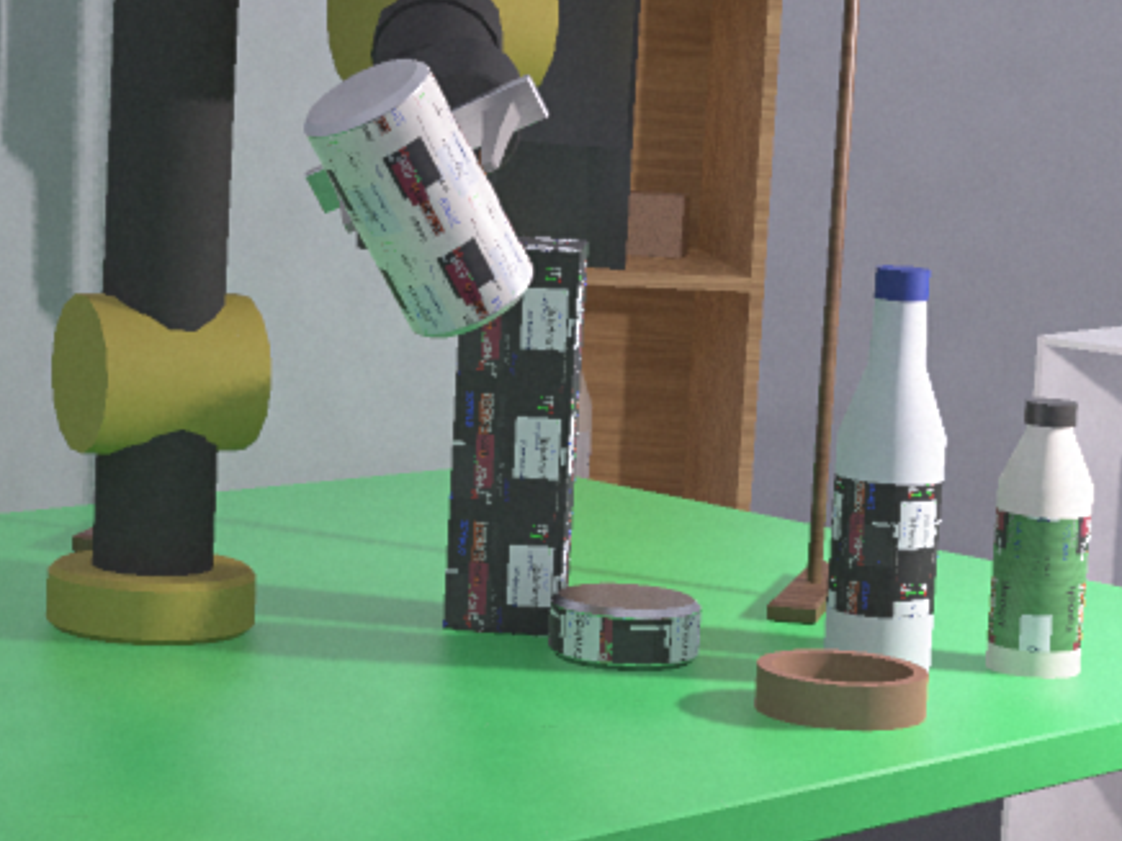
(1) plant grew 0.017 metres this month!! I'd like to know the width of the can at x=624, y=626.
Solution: ~0.08 metres
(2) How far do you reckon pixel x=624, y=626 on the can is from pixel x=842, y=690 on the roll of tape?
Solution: ~0.16 metres
